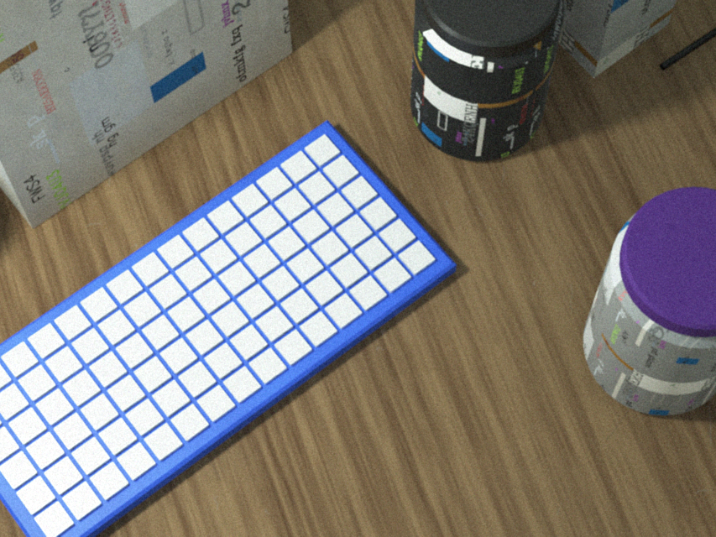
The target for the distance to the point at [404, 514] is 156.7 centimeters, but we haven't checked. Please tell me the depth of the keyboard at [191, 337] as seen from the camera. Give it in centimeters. about 89.7 centimeters
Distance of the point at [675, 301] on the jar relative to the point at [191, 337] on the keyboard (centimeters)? about 29.2 centimeters
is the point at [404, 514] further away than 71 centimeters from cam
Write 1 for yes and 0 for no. 1
